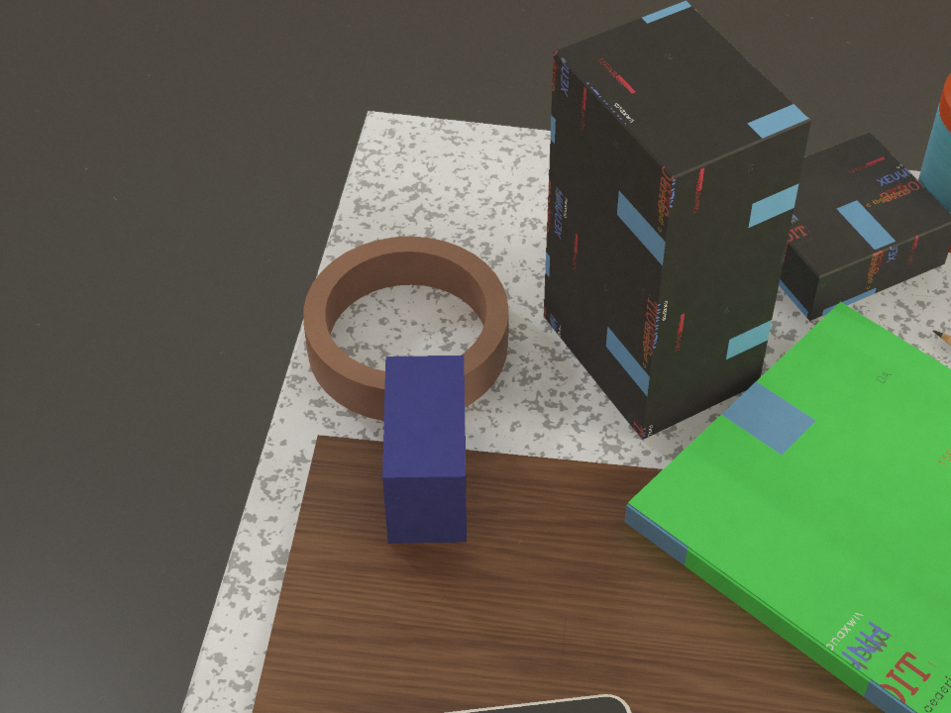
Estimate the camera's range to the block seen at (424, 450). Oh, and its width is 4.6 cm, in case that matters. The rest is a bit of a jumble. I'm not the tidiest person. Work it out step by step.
Actual span = 4.6 cm (from the question)
Edge pixels: (383, 449), (464, 448)
Span in the image = √((464 - 383)² + (449 - 448)²) = 81 px
Focal length ≈ 1670 px
Distance = focal length × actual span / span in the image = 1670 × 4.6 / 81 = 94.8 cm
